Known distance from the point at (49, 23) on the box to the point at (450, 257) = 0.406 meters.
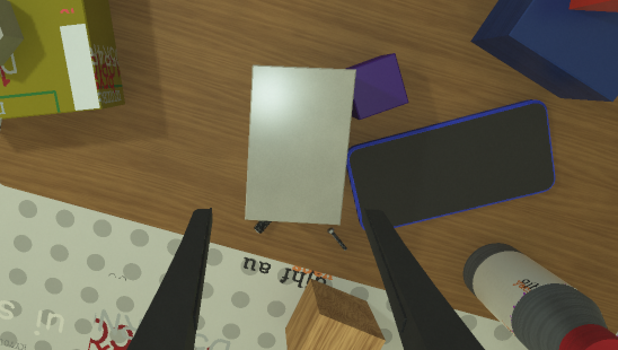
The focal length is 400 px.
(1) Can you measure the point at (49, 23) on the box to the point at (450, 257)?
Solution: 0.406 meters
